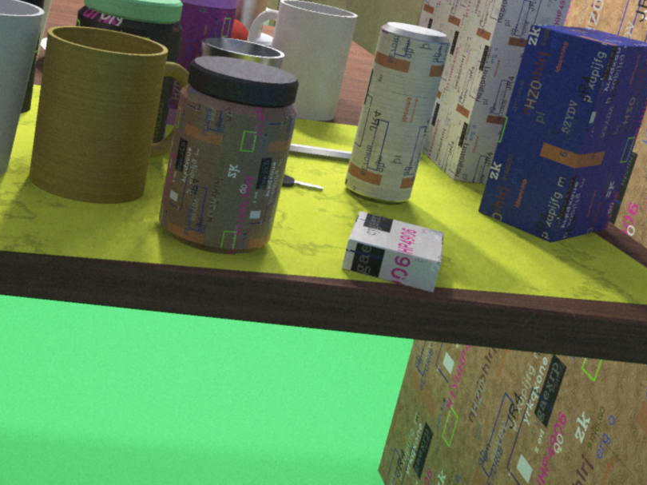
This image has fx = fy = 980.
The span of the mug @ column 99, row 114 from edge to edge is 7.8 cm.
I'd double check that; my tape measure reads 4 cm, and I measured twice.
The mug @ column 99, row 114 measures 4 cm across.
